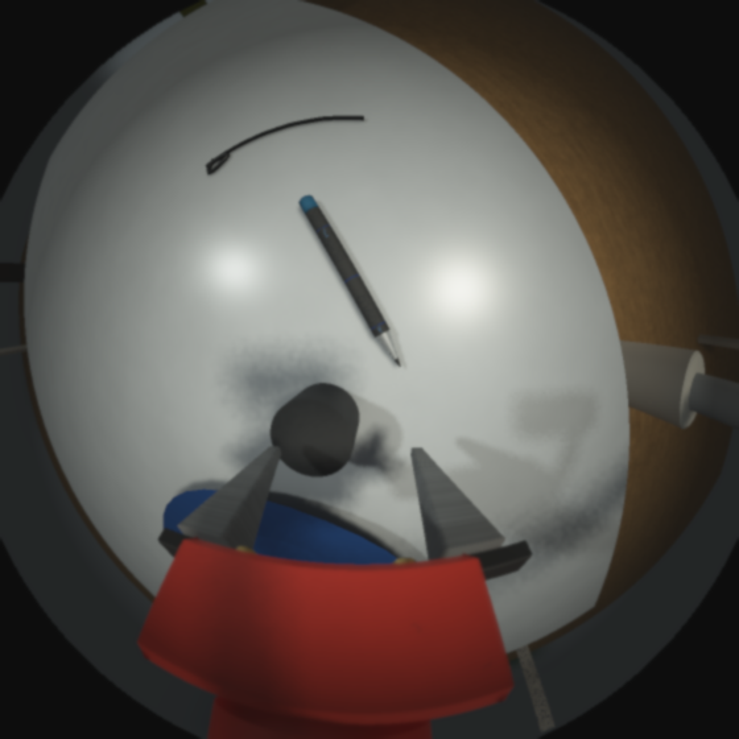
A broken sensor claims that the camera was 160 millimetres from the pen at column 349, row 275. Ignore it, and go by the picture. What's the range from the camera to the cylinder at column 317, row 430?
I'd say 110 millimetres.
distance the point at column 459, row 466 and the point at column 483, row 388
My estimate is 52 millimetres.
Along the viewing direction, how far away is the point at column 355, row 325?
Maybe 135 millimetres.
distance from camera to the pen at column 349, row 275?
I'd estimate 122 millimetres.
